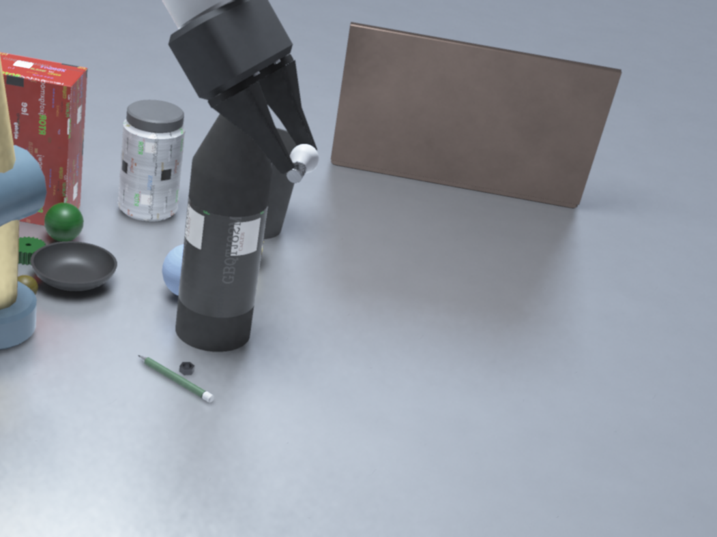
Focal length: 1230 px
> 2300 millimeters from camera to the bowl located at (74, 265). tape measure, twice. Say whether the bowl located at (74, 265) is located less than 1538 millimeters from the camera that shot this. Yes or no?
no
